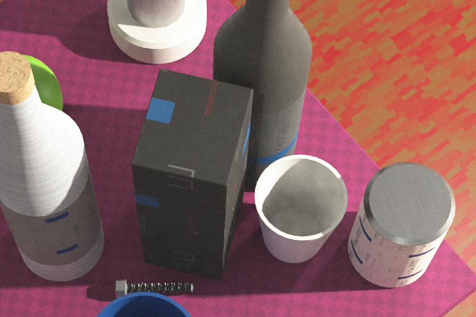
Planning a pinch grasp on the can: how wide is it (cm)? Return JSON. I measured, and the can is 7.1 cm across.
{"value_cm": 7.1}

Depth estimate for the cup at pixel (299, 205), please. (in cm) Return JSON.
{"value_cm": 100.2}

